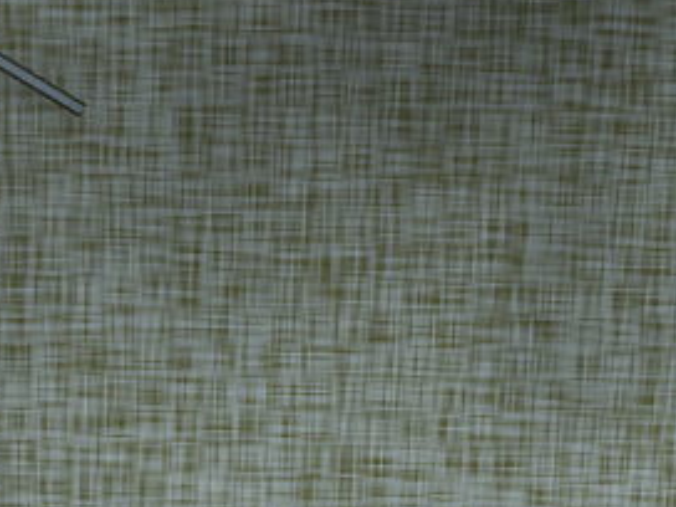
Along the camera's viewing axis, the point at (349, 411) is 249mm out.
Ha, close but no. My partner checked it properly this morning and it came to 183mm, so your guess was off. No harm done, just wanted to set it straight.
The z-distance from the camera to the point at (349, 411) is 183mm.
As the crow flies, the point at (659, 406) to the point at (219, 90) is 87mm.
